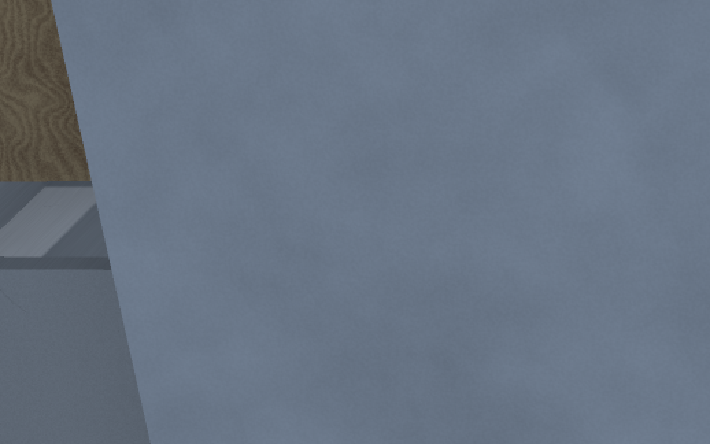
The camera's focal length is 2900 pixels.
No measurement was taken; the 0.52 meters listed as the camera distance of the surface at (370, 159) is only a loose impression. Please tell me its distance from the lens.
Approx. 0.733 meters

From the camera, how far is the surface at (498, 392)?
Approx. 0.75 meters

